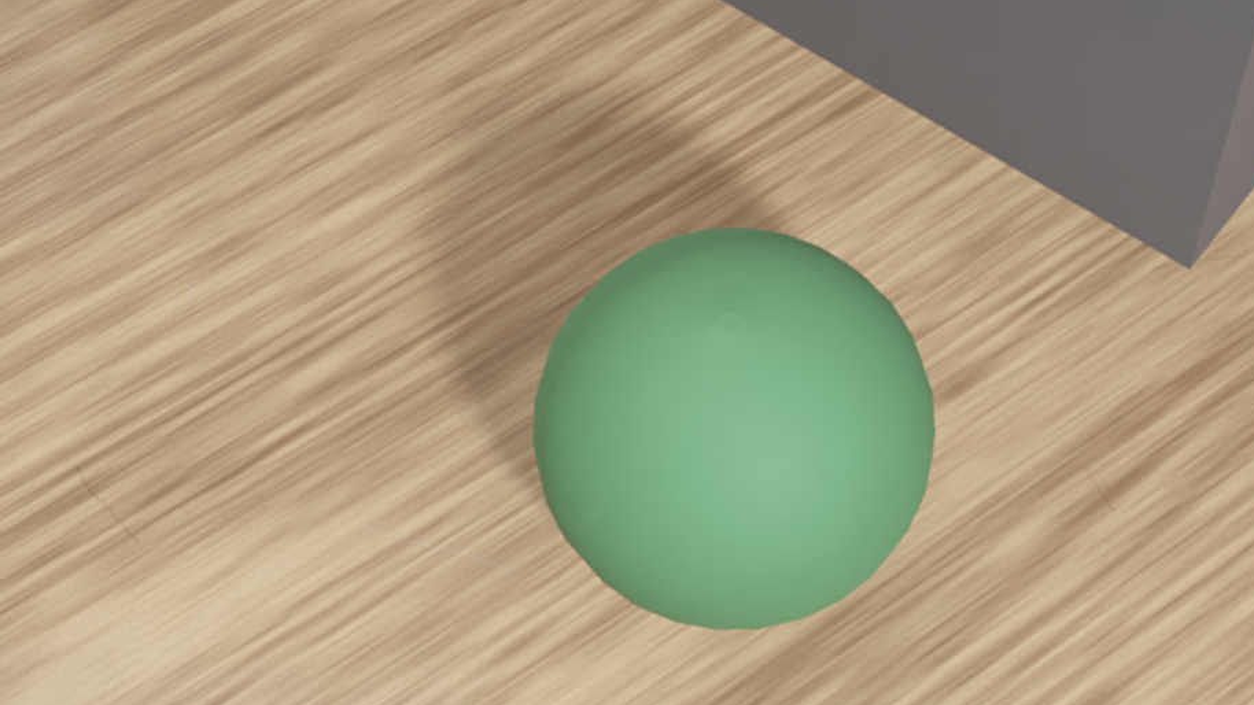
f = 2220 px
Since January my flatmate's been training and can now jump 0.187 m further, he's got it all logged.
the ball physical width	0.055 m
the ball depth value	0.286 m
